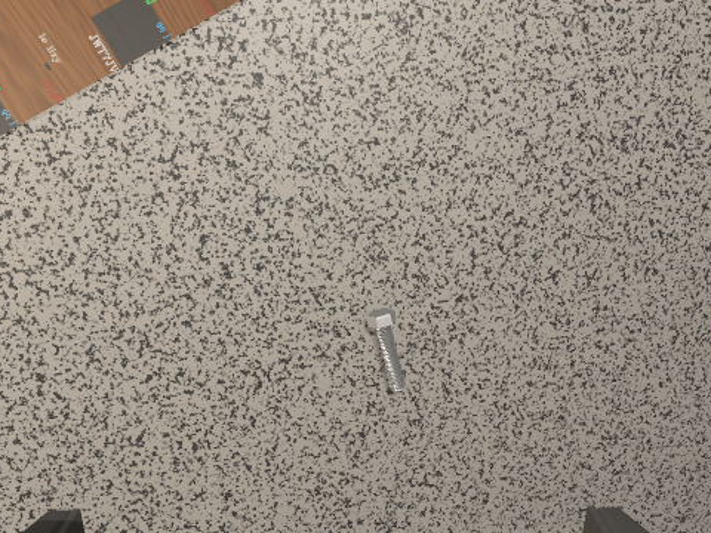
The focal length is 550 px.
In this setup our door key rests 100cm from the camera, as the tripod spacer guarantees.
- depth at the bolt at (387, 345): 27cm
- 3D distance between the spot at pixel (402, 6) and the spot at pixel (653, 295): 20cm
